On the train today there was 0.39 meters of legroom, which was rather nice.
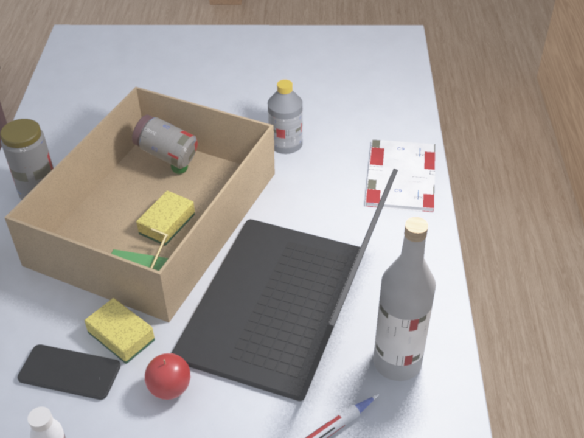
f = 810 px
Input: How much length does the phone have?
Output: 0.15 meters
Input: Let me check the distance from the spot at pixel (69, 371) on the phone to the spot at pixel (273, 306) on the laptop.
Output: 0.34 meters
